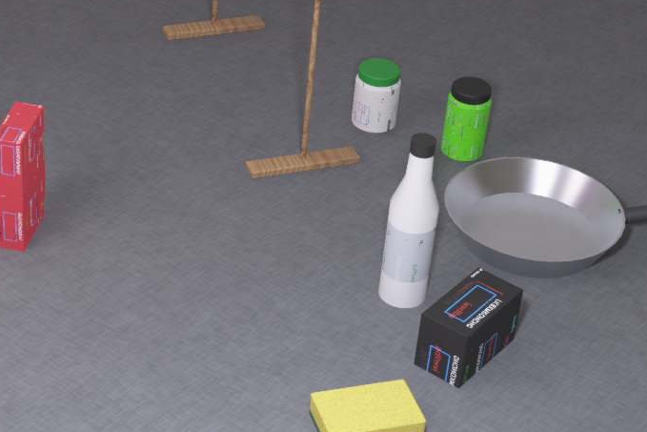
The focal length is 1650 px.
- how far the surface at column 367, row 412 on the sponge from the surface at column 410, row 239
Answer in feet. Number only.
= 0.8
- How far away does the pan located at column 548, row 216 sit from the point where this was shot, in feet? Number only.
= 7.4
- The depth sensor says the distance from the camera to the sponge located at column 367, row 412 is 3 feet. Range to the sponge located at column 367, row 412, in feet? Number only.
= 3
